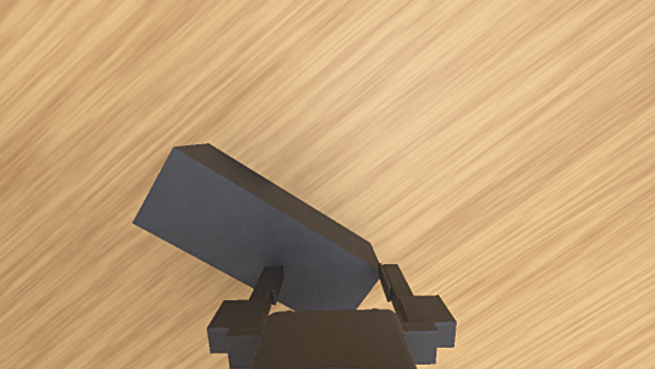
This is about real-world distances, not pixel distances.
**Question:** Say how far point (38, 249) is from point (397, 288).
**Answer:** About 0.284 meters.

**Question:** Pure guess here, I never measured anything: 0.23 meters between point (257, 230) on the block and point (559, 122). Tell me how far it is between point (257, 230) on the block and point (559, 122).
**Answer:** About 0.245 meters.

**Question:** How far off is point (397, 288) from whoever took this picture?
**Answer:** About 0.136 meters.

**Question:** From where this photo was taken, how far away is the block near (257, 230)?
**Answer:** About 0.162 meters.

